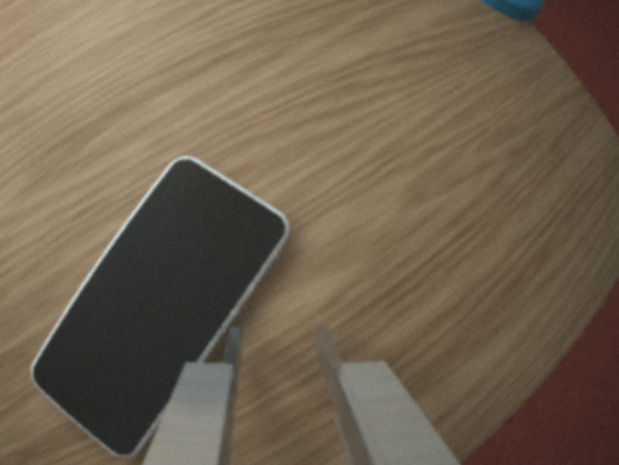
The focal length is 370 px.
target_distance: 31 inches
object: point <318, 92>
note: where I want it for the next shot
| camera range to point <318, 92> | 9 inches |
